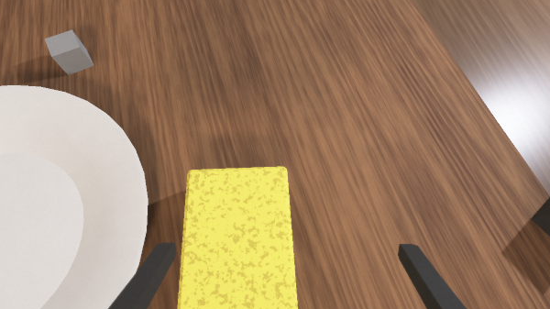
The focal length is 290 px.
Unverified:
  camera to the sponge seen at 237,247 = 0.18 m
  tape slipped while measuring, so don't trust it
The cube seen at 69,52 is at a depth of 0.21 m.
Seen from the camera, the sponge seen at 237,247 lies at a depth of 0.15 m.
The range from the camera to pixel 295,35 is 0.25 m.
